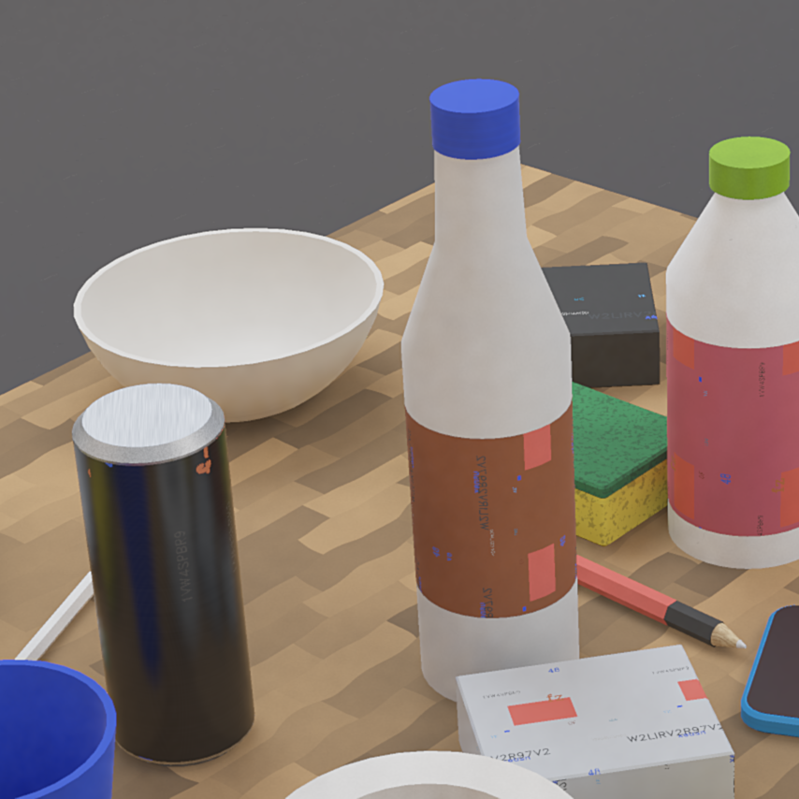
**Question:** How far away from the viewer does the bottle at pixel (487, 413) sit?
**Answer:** About 883 millimetres from the camera.

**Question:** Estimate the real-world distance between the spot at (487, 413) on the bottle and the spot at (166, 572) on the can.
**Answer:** It comes to 124 millimetres.

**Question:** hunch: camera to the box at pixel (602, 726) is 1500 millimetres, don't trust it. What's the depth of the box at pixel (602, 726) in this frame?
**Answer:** Somewhere near 879 millimetres.

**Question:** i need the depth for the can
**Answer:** About 881 millimetres from the camera.

